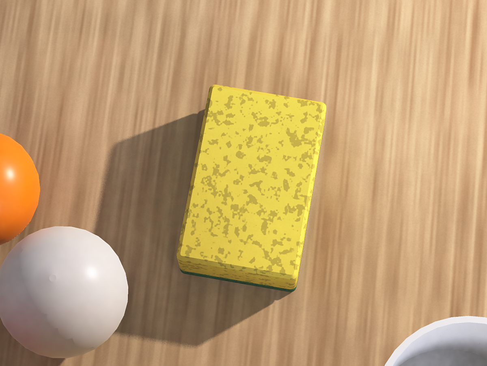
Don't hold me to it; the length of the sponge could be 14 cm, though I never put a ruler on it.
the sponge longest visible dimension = 10.1 cm.
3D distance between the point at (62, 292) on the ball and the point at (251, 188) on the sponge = 11.4 cm.
